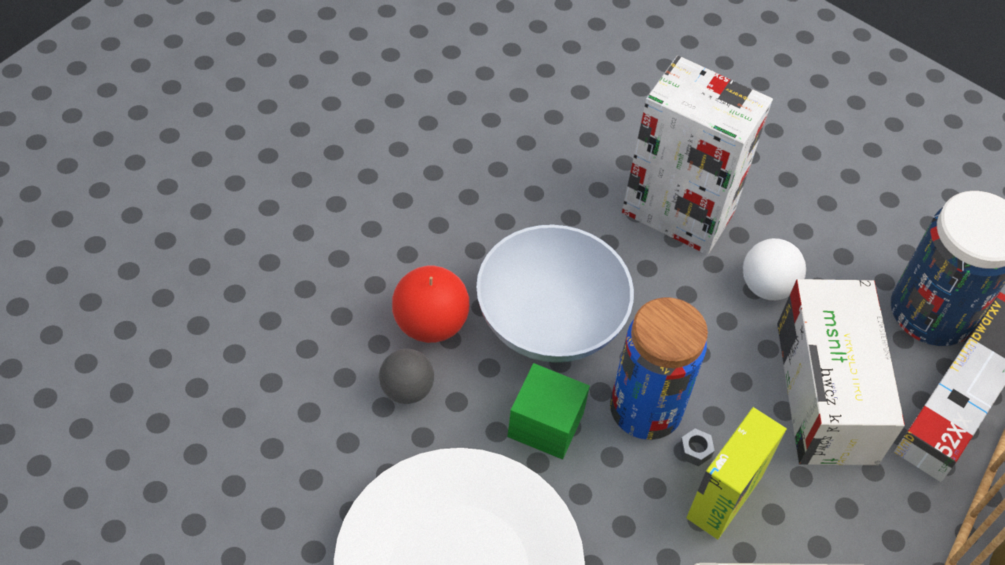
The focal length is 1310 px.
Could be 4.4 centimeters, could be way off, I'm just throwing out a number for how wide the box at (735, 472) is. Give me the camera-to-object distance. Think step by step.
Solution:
Physical span ≈ 3.8 cm
Opposite edges: (715, 458), (754, 486)
Span in pixels = √((754 - 715)² + (486 - 458)²) = 48 px
Distance from the camera = focal length × physical span / span in pixels = 1310 × 3.8 / 48 = 103.7 cm
